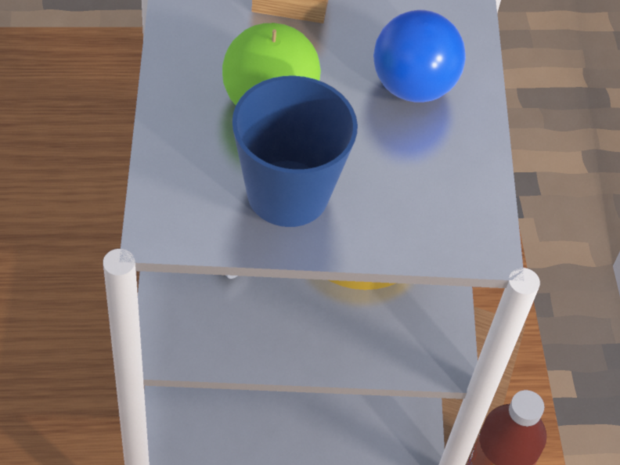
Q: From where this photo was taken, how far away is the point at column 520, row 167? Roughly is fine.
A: 236 cm
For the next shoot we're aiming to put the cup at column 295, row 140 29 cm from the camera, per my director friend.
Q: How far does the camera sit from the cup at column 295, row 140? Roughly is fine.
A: 90 cm
